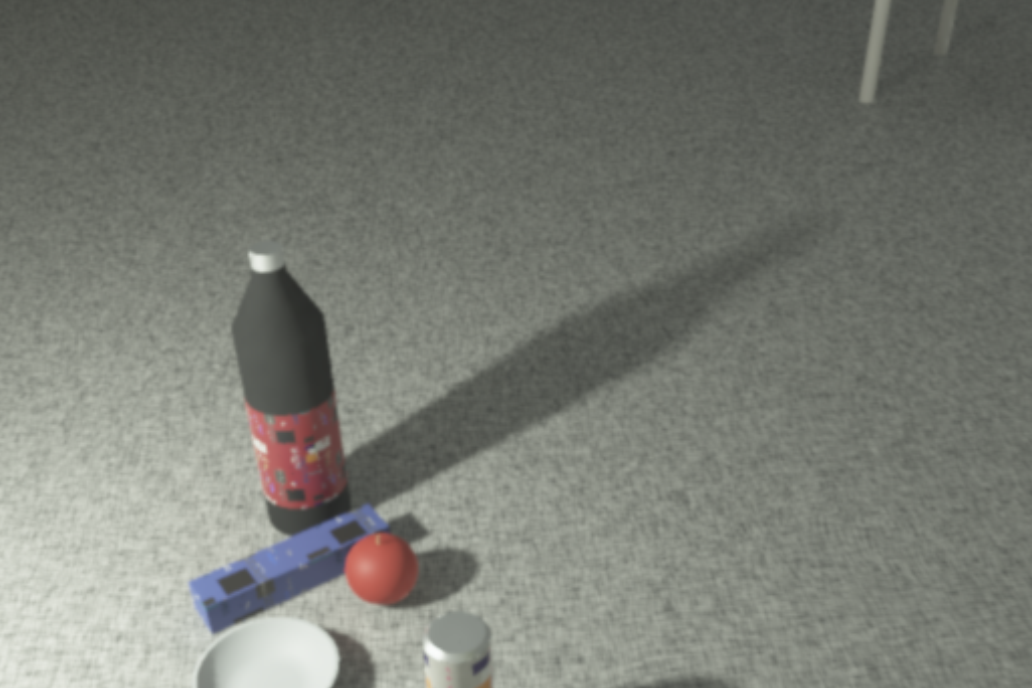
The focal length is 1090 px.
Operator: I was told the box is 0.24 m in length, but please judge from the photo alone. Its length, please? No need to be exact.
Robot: Roughly 0.19 m
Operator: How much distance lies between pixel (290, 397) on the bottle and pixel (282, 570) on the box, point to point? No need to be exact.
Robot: Roughly 0.17 m
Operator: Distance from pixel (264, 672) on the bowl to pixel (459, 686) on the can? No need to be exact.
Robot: Roughly 0.23 m
